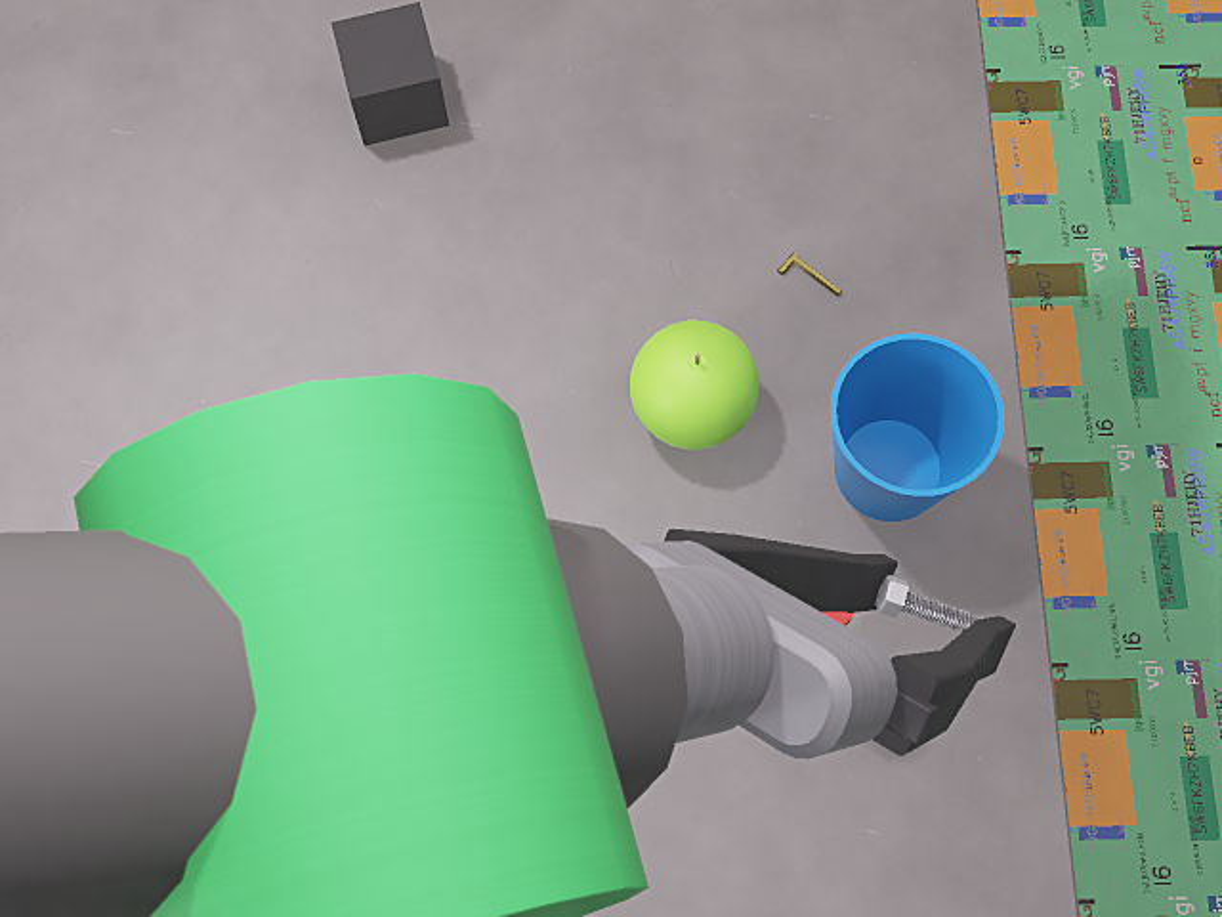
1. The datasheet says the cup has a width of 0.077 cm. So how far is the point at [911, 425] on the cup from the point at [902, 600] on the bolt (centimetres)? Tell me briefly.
About 33.3 cm.
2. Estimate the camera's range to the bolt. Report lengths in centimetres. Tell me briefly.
Roughly 55.8 cm.
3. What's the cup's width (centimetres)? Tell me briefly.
It looks closer to 9.1 cm, so I'd double-check that 0.077 cm.
